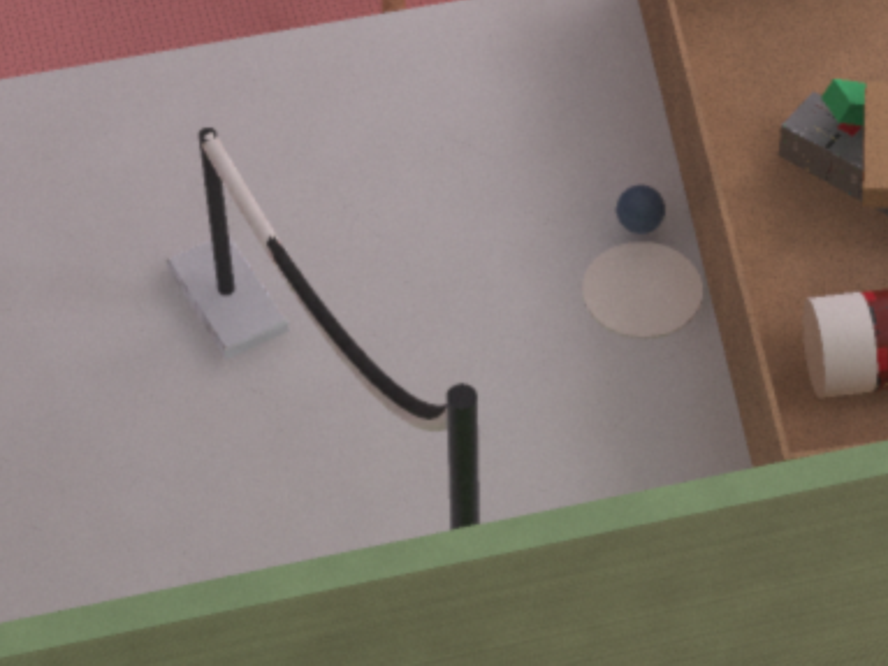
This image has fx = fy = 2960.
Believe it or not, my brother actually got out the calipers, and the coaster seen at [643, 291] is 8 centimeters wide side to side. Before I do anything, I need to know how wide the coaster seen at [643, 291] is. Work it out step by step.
True size ≈ 8.0 cm (from the question)
There's nothing to calculate: the width is 8.0 cm.
